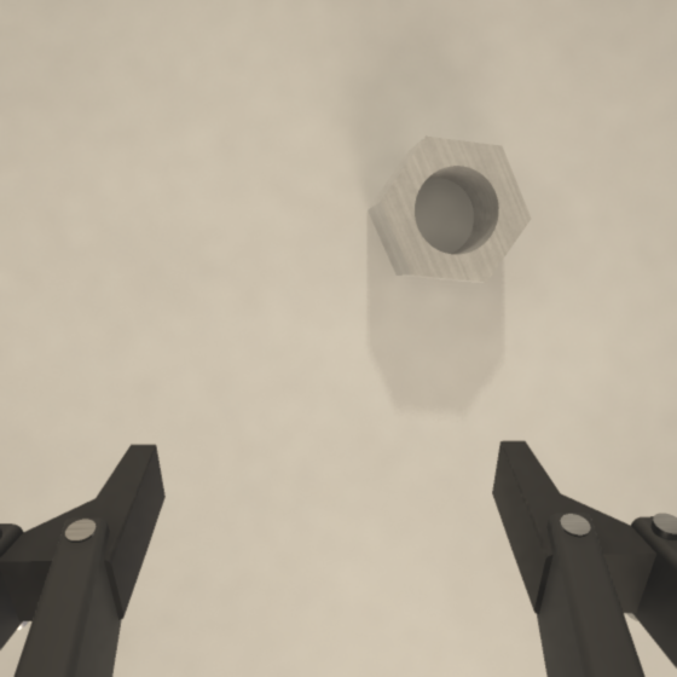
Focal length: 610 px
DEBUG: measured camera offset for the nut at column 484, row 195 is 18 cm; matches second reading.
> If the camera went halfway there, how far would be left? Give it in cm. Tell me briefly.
Going by the figure you gave, it's 9 cm.
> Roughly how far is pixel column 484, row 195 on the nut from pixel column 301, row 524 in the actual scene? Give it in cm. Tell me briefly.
It comes to 11.6 cm.
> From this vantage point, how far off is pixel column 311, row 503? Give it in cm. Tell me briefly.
It's 19.5 cm away.
